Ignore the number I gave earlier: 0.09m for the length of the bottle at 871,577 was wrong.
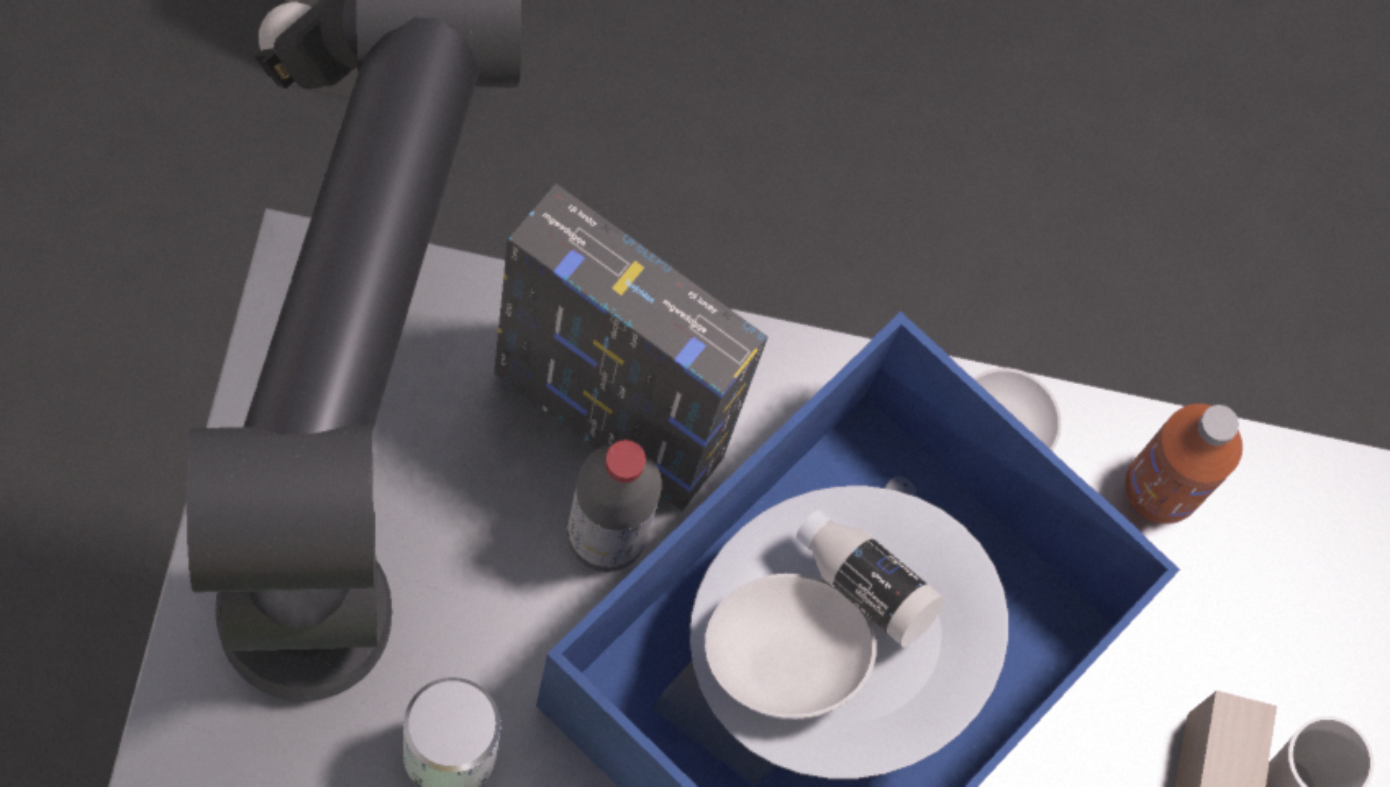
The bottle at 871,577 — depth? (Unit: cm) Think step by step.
Actual span ≈ 12.7 cm
Edge pixels: (804, 520), (928, 626)
Apparent span = √((928 − 804)² + (626 − 520)²) = 163 px
Focal length ≈ 2580 px
Distance = focal length × actual span / apparent span = 2580 × 12.7 / 163 = 201.0 cm
